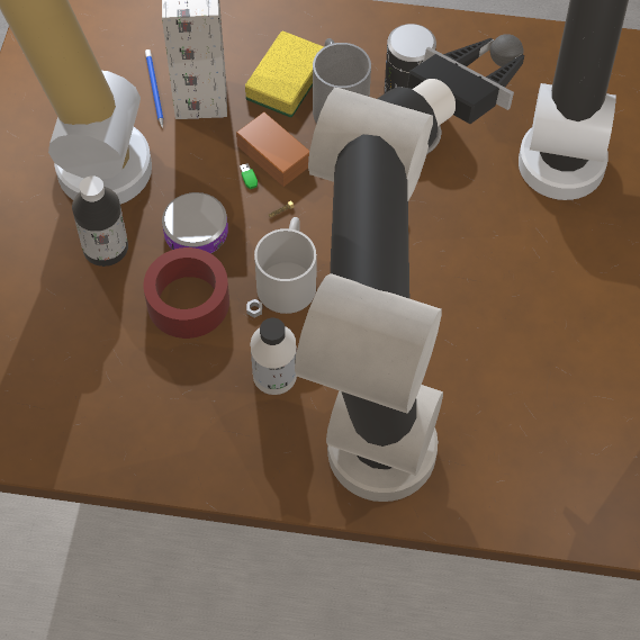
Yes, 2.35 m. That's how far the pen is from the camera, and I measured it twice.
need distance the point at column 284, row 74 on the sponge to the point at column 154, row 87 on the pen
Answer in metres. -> 0.22 m
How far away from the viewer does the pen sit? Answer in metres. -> 2.35 m
